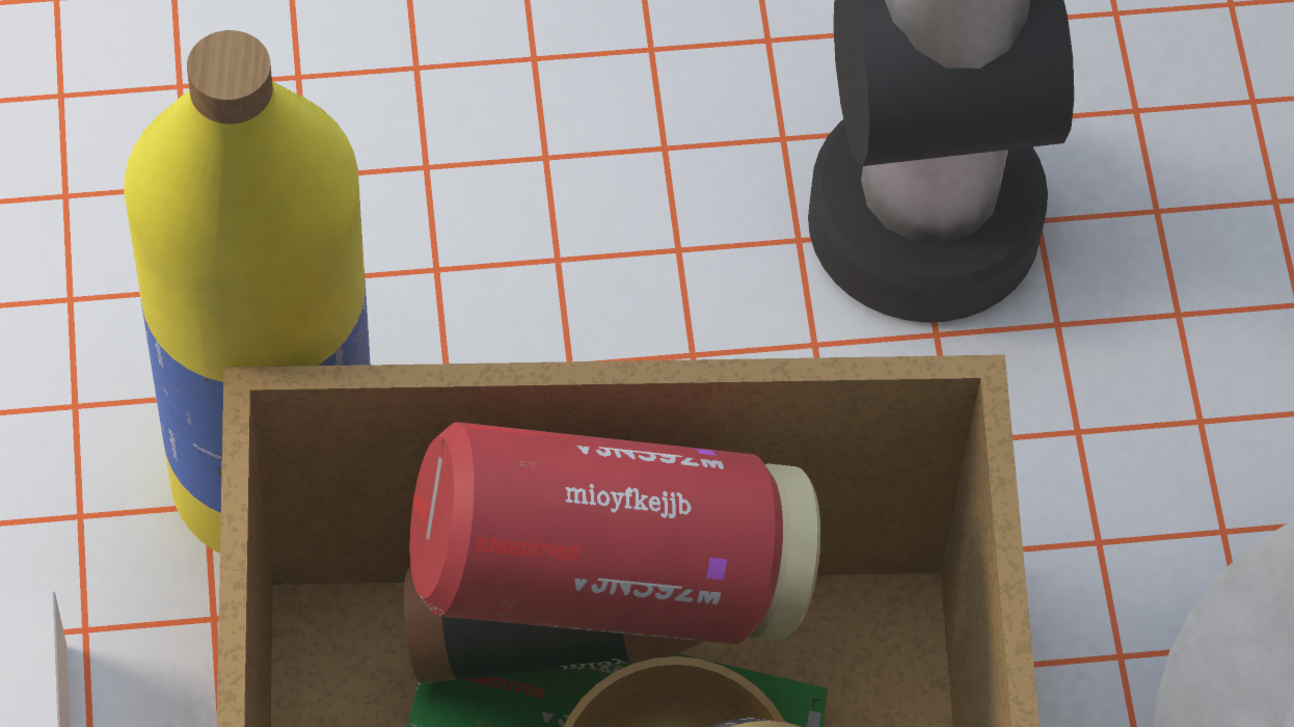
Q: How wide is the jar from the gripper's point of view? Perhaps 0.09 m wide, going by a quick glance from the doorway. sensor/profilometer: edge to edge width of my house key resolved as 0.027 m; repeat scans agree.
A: 0.07 m or so.
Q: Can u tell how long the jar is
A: I'd put the jar at 0.15 m.
